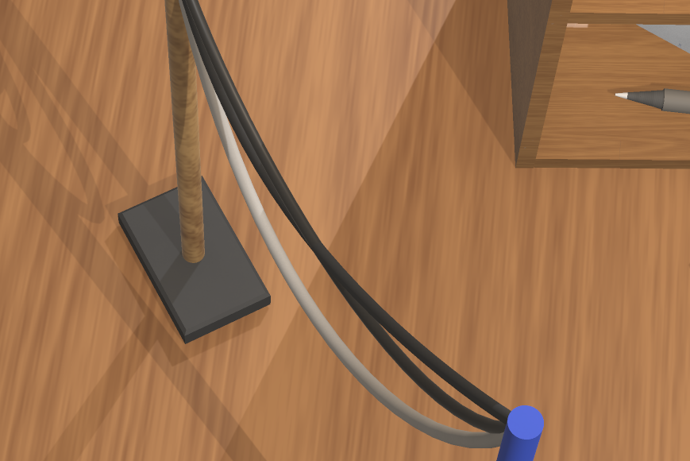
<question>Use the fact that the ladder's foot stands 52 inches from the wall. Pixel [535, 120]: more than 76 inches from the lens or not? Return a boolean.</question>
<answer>False</answer>
